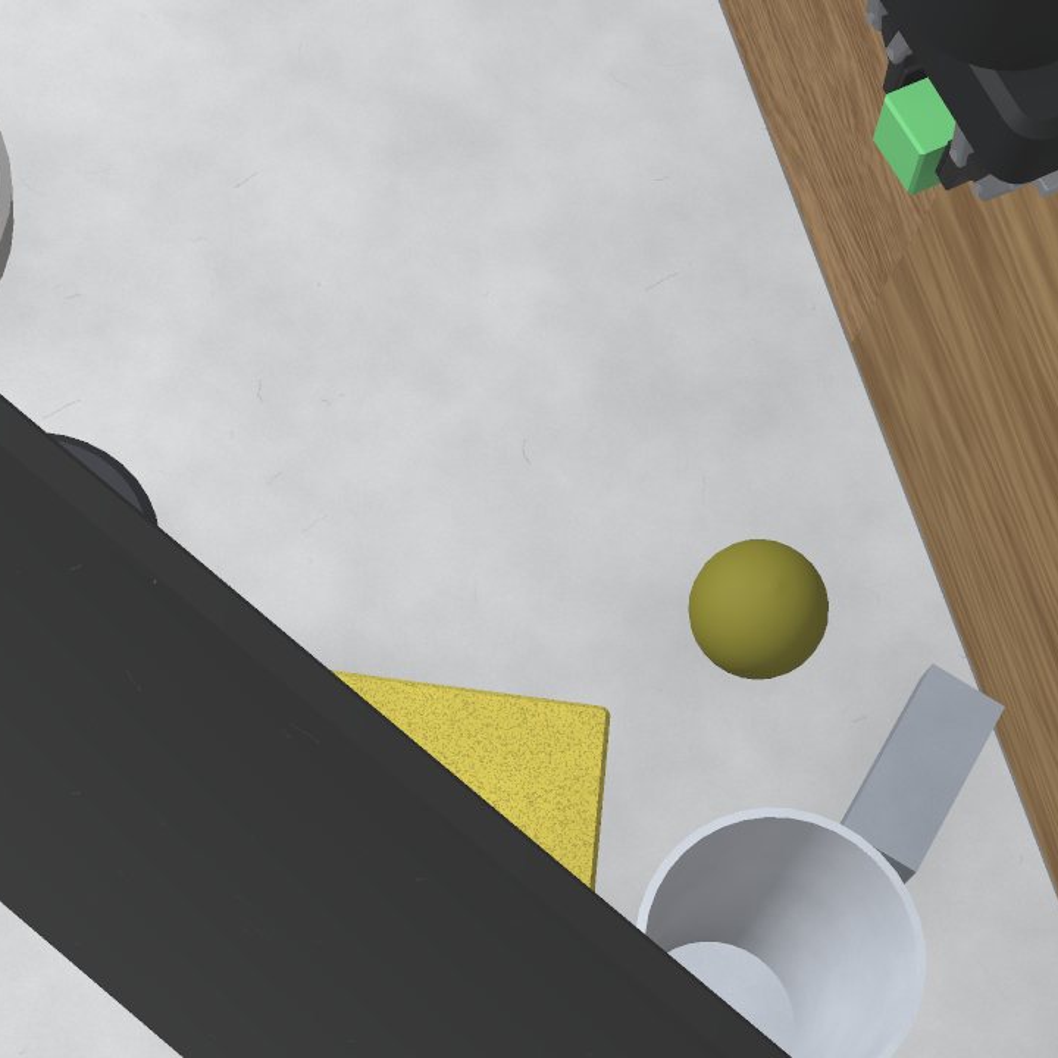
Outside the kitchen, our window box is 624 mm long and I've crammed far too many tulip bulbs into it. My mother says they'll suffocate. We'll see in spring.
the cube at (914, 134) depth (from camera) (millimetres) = 974
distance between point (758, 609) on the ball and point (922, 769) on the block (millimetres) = 84
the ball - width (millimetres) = 47
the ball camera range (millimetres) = 950
